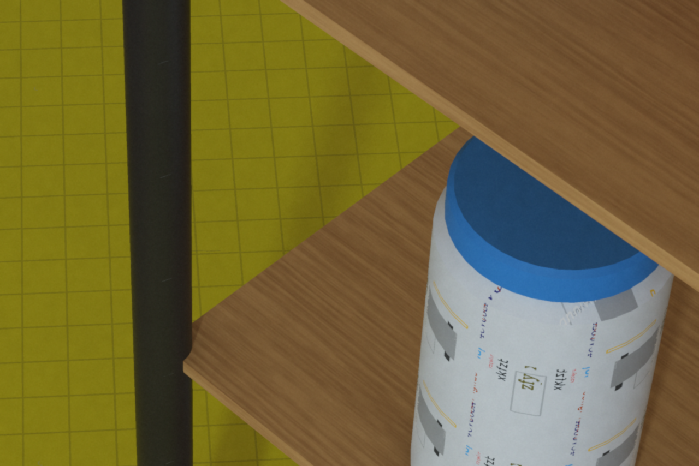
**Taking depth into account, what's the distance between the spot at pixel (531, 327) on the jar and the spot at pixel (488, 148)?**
roughly 0.061 m

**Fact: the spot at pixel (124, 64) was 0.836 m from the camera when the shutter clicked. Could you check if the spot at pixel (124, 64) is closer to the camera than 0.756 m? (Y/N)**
N.

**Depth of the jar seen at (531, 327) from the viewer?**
The depth is 0.796 m.

